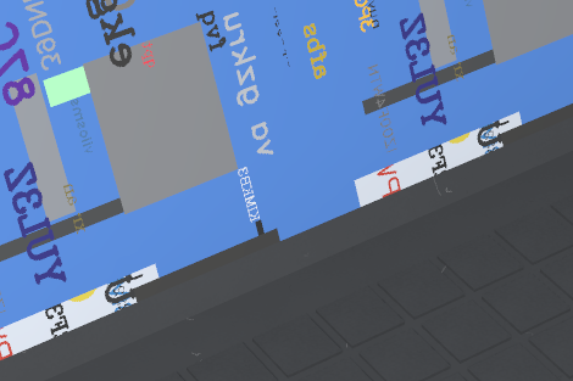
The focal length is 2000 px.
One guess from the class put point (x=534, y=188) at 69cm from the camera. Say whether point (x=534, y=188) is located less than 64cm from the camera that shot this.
Yes

